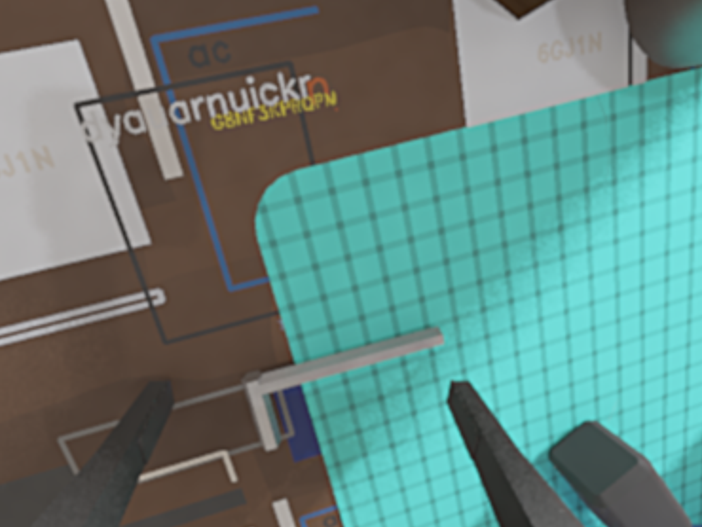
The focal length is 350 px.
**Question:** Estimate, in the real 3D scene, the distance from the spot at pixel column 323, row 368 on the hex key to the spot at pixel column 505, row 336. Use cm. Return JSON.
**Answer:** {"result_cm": 7.1}

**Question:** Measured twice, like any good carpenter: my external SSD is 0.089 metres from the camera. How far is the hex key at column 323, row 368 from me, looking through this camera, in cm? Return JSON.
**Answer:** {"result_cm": 11.7}

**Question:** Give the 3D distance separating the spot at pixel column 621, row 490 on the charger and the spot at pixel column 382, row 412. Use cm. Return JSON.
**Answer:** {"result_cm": 8.6}

